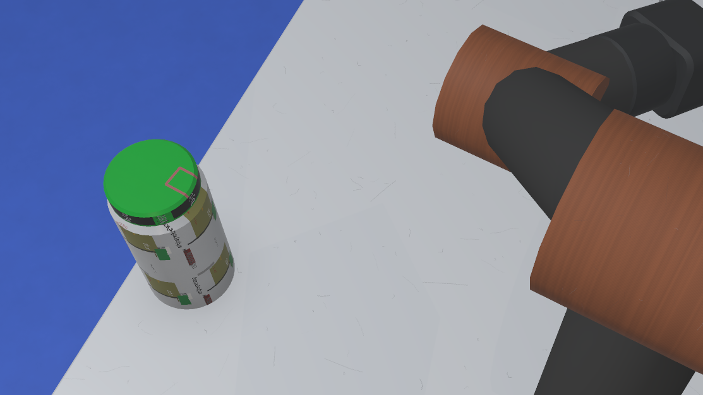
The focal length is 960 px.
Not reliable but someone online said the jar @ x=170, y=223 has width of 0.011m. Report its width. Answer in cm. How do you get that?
Depth: about 63.7 cm
Edges: (128, 246), (213, 201)
Size in the image = sqrt((213 - 128)^2 + (246 - 201)^2) = 96 px
Actual size = depth * size in the image / focal length = 63.7 * 96 / 960 = 6.4 cm
